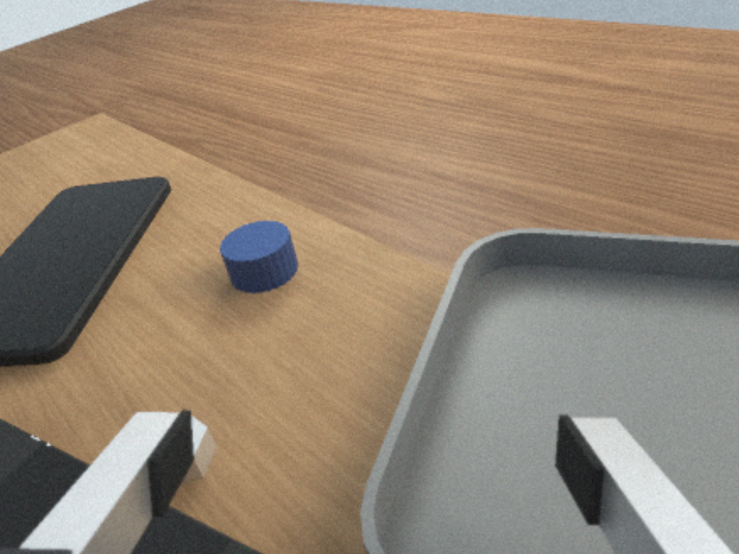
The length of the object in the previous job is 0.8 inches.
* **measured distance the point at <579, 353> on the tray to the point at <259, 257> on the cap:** 4.9 inches
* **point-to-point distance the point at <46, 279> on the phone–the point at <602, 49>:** 14.5 inches
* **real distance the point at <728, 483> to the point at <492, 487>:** 2.3 inches
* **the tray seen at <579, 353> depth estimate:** 7.8 inches
